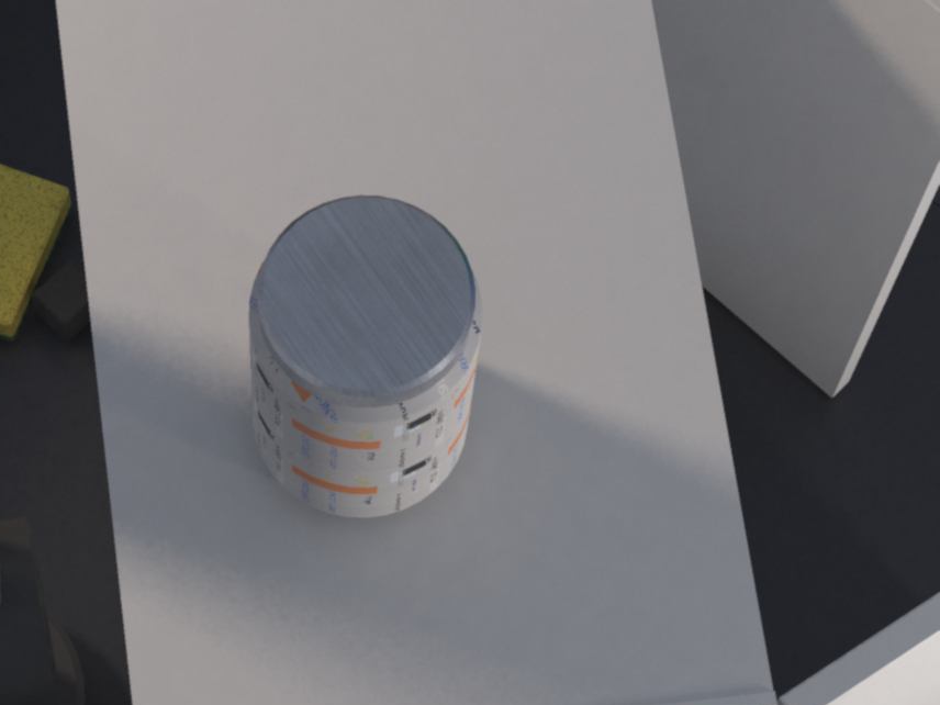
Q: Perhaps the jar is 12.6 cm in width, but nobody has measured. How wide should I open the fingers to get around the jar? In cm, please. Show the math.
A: Depth ~ 119.2 cm
Edge pixels: (250, 356), (477, 356)
Size in the image = 477 - 250 = 227 px
Focal length ~ 3180 px
Physical size = depth * size in the image / focal length = 119.2 * 227 / 3180 = 8.5 cm
